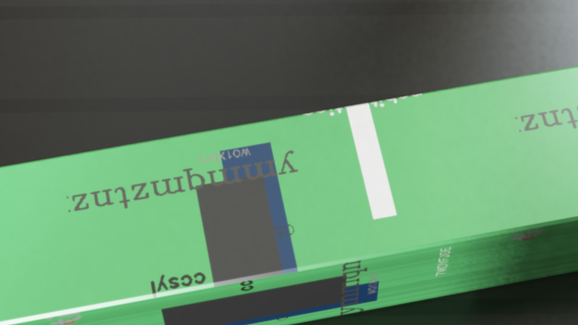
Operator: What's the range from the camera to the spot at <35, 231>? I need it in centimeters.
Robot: It's 38.6 centimetres away.
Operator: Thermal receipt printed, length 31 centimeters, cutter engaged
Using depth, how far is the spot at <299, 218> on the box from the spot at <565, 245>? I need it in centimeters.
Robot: 7.2 centimetres
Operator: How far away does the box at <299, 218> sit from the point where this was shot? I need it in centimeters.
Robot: The camera is 38.6 centimetres from the box at <299, 218>.
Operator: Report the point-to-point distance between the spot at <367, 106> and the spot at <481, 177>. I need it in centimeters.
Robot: Estimated: 3.6 centimetres.
